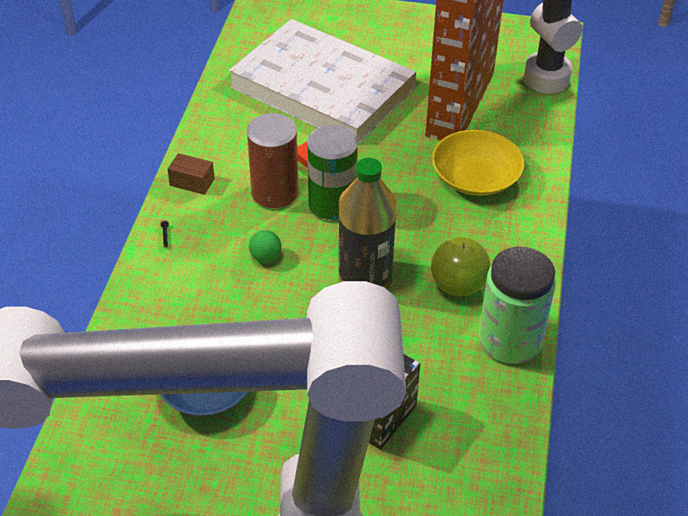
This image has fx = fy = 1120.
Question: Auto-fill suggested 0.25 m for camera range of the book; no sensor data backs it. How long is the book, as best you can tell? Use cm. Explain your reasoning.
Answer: Depth ≈ 169.4 cm
Endpoints: (252, 51), (392, 110)
Size in pixels = √((392 - 252)² + (110 - 51)²) = 152 px
Physical size = depth · size in pixels / focal length = 169.4 · 152 / 1120 = 23.0 cm
